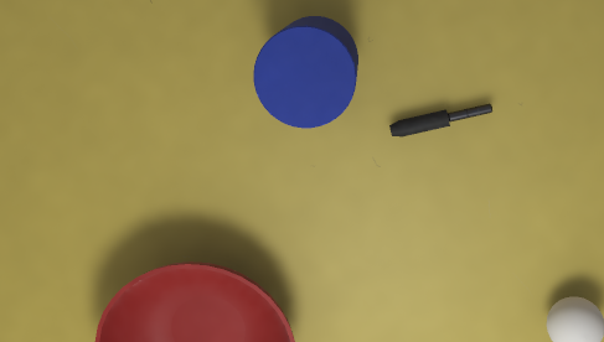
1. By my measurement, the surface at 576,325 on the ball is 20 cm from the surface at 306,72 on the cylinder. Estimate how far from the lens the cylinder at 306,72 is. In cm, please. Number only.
30.1
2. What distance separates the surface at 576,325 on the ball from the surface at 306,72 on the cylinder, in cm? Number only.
20
